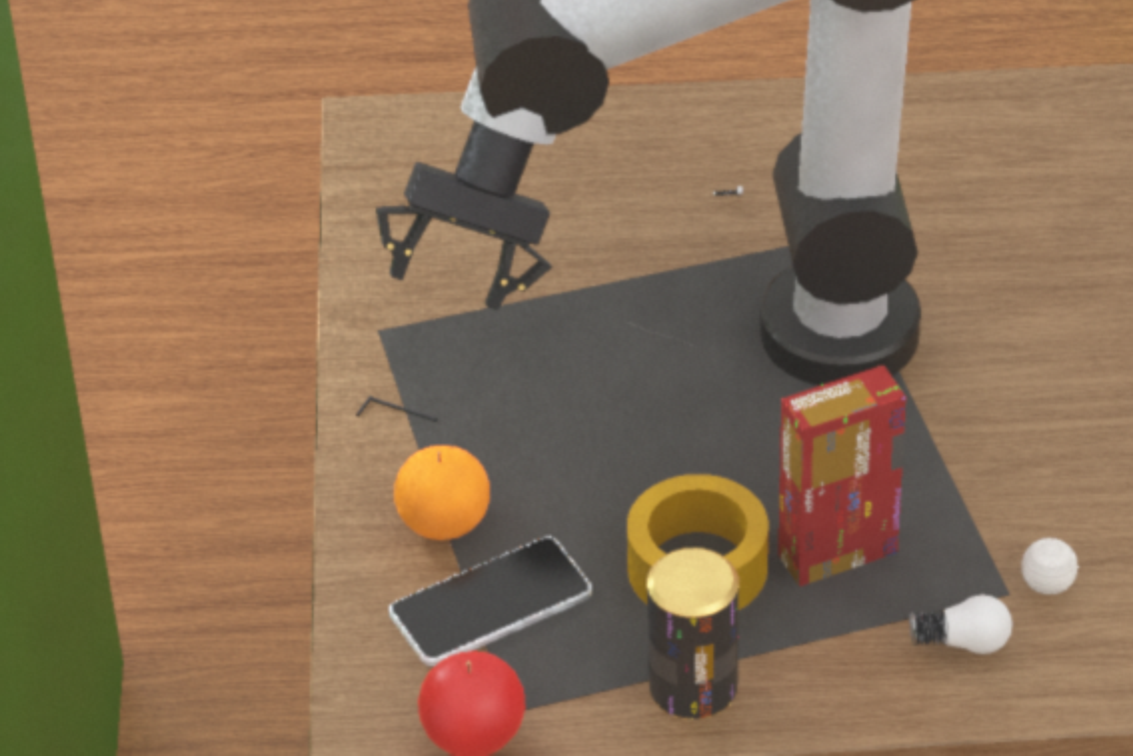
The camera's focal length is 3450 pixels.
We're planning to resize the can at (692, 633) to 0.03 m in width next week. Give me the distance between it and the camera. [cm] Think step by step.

Real size ≈ 6.4 cm
Opposite edges: (648, 634), (736, 634)
Apparent size = 736 − 648 = 88 px
Distance = focal length × real size ÷ apparent size = 3450 × 6.4 ÷ 88 = 250.9 cm
